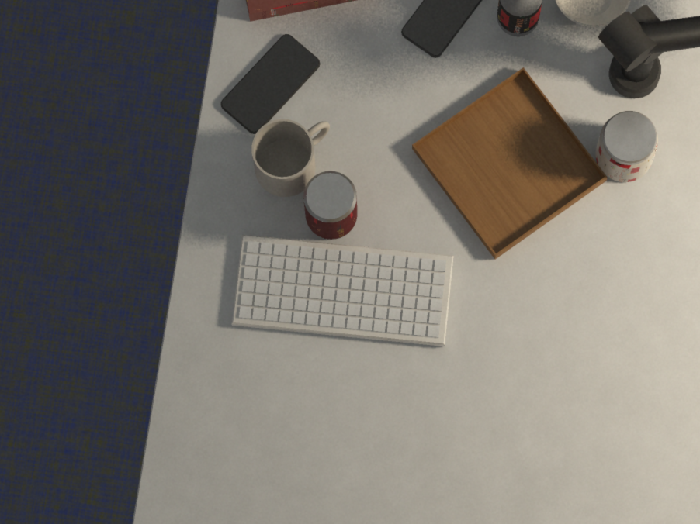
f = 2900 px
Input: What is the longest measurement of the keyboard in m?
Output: 0.3 m
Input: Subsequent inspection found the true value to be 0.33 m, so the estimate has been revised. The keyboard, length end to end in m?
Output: 0.33 m
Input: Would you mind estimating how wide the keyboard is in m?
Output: 0.14 m
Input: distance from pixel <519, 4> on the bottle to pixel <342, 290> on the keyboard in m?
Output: 0.52 m
